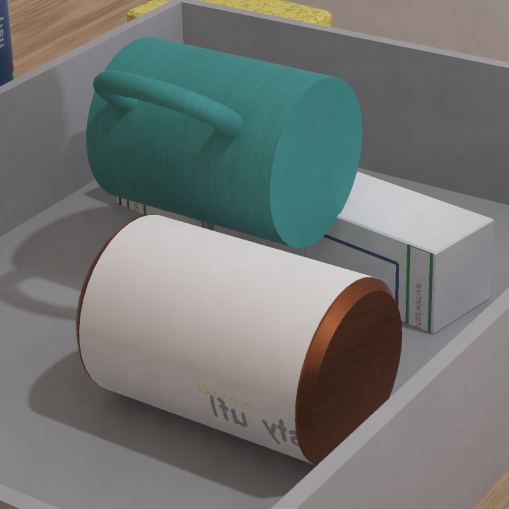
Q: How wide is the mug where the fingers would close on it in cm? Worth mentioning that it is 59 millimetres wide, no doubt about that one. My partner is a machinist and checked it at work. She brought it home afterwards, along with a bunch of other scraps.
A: 5.9 centimetres
